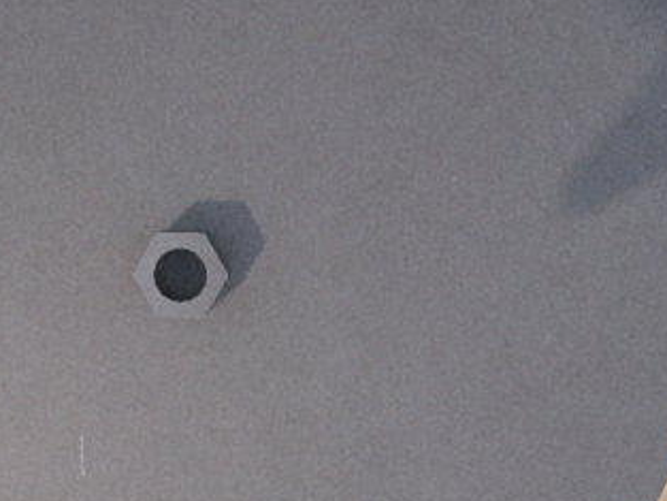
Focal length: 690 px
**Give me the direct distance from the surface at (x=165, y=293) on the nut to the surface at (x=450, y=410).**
0.101 m

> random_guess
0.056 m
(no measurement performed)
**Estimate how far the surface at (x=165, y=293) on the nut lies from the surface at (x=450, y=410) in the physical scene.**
0.101 m

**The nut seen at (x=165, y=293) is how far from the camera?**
Maybe 0.21 m.

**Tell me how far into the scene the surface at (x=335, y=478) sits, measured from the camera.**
0.226 m from the camera.

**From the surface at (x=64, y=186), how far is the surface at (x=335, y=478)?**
My estimate is 0.133 m.

